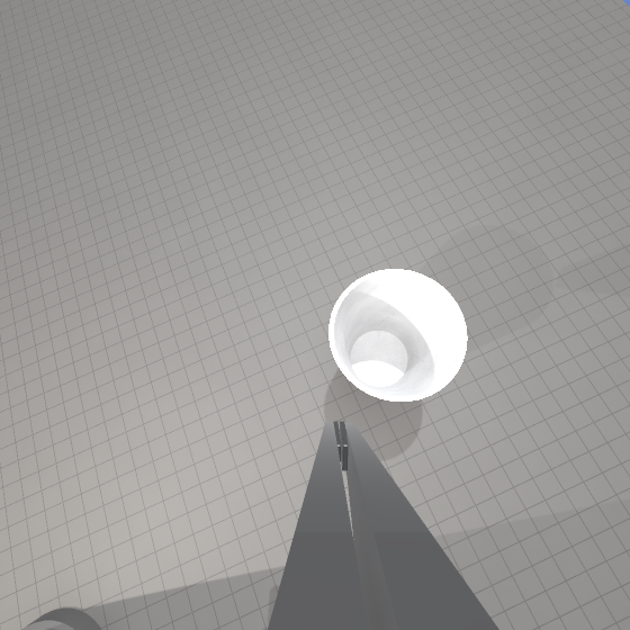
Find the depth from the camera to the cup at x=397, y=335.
307 mm
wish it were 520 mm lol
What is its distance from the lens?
307 mm
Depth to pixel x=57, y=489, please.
303 mm
